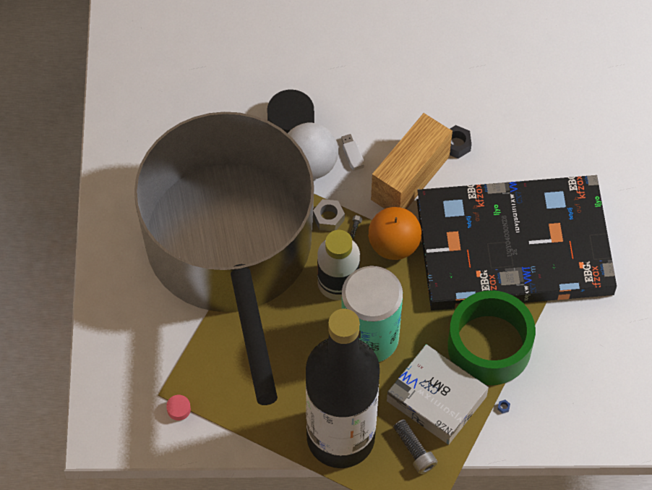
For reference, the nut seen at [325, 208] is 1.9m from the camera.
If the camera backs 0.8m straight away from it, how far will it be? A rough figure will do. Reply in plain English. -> It works out to 2.7m.
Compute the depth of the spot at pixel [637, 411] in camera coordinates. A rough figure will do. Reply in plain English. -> The depth of the spot at pixel [637, 411] is 1.8m.
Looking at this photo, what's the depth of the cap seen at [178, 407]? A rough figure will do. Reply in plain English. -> The cap seen at [178, 407] is at a depth of 1.8m.
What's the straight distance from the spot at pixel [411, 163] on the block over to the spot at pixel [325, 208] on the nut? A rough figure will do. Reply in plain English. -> The direct distance between the spot at pixel [411, 163] on the block and the spot at pixel [325, 208] on the nut works out to 0.1m.
